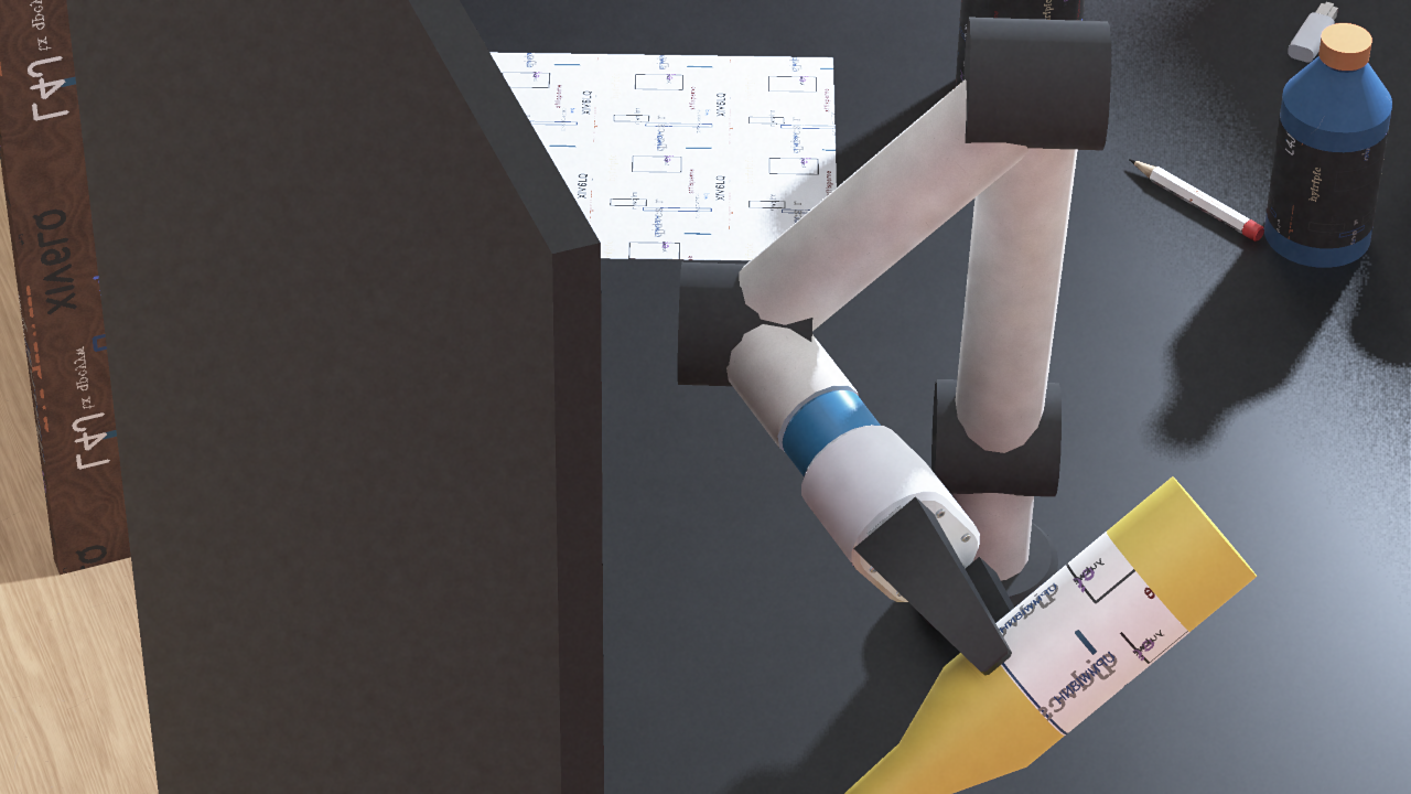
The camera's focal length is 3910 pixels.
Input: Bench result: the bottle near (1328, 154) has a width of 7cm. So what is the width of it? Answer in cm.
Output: According to the information above, 7cm.
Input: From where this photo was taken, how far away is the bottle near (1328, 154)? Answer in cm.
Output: The camera is 255cm from the bottle near (1328, 154).
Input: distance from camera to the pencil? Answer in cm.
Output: The depth is 265cm.
